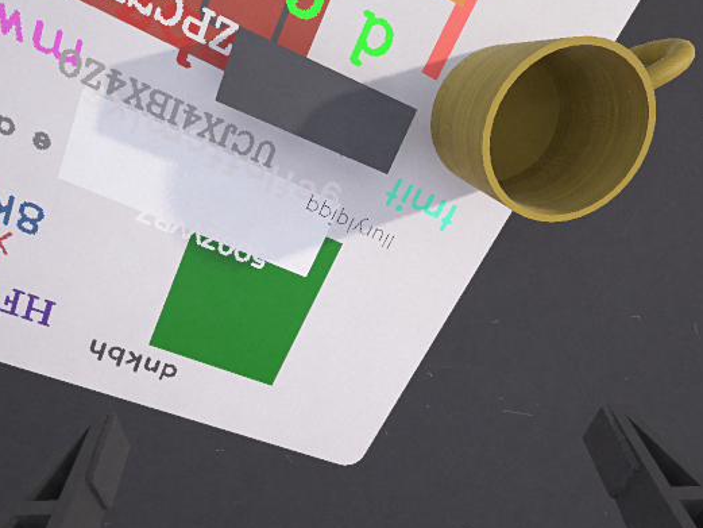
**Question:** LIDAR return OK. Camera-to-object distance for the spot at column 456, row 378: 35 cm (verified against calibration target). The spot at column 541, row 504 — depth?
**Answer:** About 40.6 cm

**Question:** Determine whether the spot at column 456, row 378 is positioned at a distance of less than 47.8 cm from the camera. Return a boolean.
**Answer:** True

